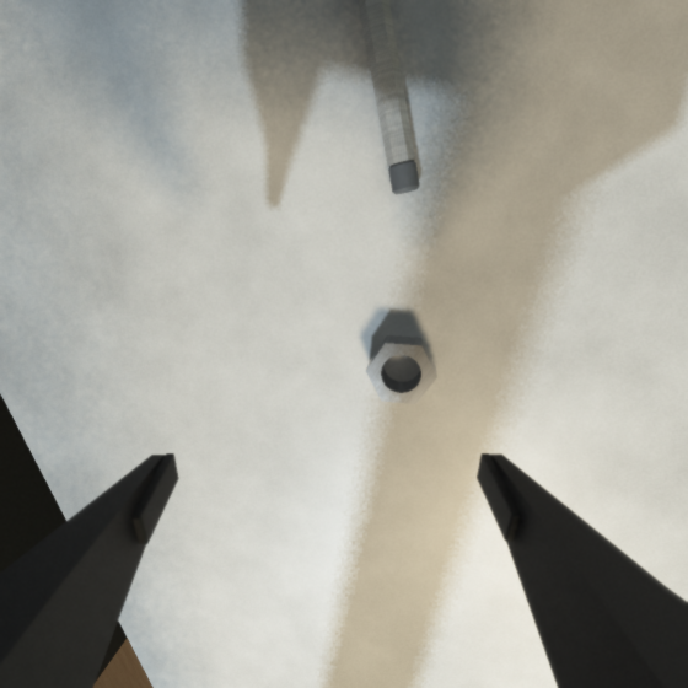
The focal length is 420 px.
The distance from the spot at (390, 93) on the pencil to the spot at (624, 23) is 3.2 in.
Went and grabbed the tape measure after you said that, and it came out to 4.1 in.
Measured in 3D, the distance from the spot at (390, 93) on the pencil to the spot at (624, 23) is 4.1 in.
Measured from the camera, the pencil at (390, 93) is 7.5 in away.
